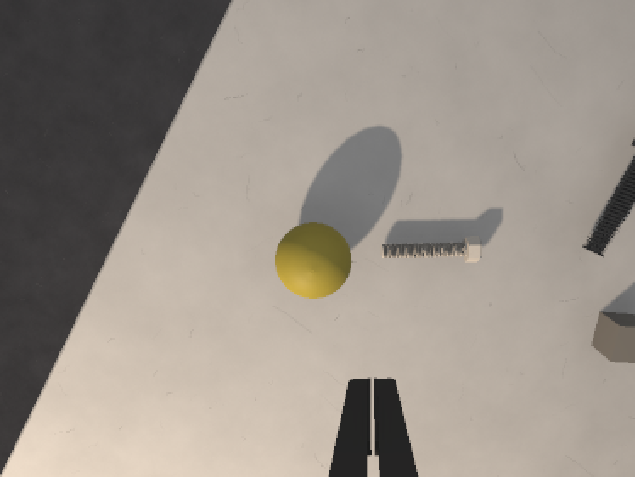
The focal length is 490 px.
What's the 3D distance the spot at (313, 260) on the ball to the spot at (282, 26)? 16.7 centimetres
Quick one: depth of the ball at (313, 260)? 34.4 centimetres
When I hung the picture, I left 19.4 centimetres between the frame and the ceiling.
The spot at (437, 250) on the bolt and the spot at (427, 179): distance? 5.7 centimetres
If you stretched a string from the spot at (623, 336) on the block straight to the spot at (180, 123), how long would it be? 38.9 centimetres
